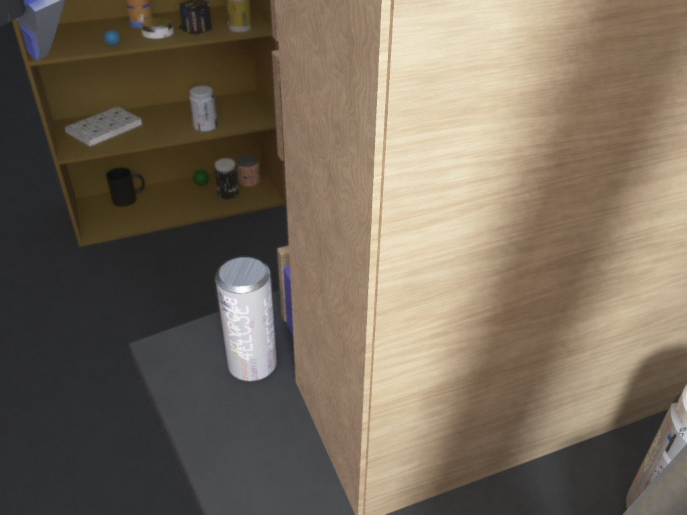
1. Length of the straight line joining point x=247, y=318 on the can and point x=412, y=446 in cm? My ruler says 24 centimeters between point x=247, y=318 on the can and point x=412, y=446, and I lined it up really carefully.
24 cm.
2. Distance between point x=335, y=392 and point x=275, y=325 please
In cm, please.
26.9 cm.
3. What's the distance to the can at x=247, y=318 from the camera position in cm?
75.1 cm.
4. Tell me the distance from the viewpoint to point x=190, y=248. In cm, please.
239.7 cm.
